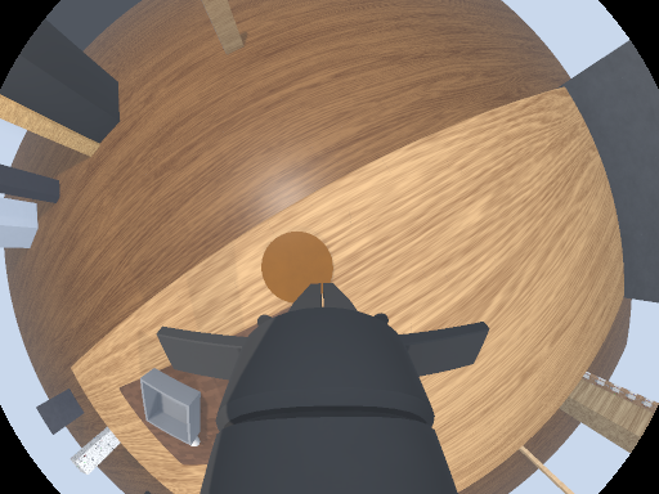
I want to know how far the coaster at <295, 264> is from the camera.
Approximately 293 mm

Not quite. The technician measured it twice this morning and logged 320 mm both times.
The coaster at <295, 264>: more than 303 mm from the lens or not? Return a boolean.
True

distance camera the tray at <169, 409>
Approximately 307 mm

